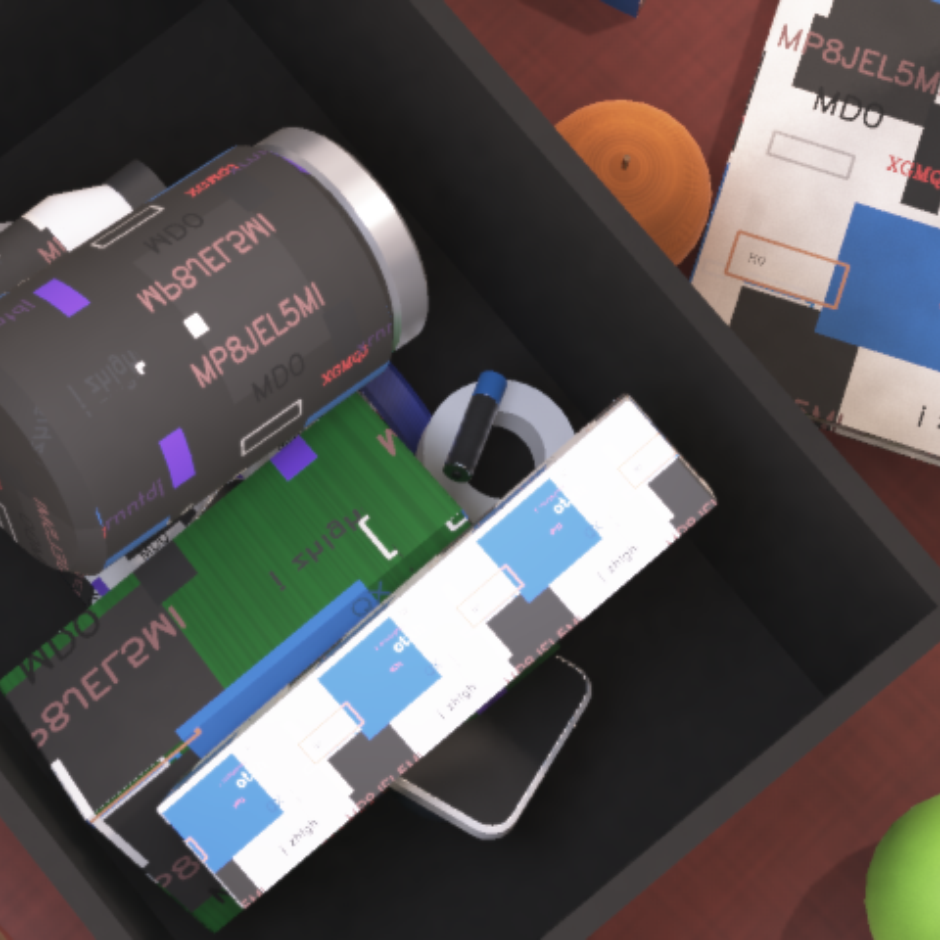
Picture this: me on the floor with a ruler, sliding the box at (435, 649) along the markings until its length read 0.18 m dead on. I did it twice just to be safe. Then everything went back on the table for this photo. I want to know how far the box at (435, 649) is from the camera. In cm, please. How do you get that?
Actual span = 18.0 cm (your figure)
Endpoints: (199, 856), (672, 446)
Apparent span = √((672 - 199)² + (856 - 446)²) = 626 px
Focal length ≈ 2680 px
Distance from the camera = focal length × actual span / apparent span = 2680 × 18.0 / 626 = 77.1 cm
